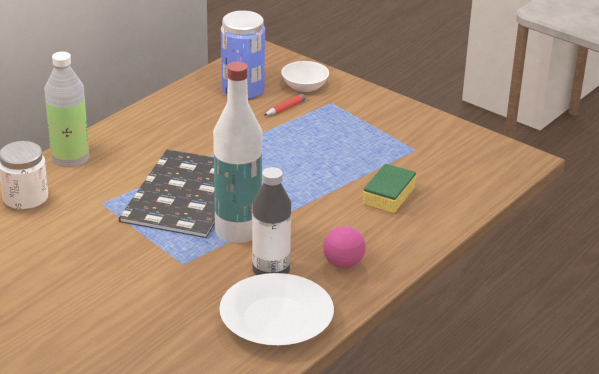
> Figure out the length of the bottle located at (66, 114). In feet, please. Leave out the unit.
0.7
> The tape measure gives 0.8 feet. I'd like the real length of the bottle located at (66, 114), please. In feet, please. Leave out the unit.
0.8
